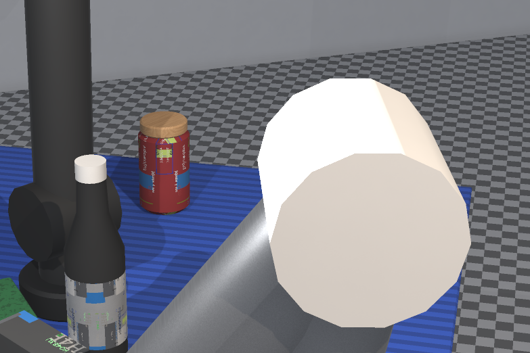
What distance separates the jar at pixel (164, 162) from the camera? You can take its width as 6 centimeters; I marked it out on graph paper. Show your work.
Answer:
Real span ~ 6.0 cm (from the question)
Edges: (139, 162), (189, 162)
Apparent span = 189 - 139 = 50 px
Focal length ~ 1260 px
Depth = focal length * real span / apparent span = 1260 * 6.0 / 50 = 151.2 cm
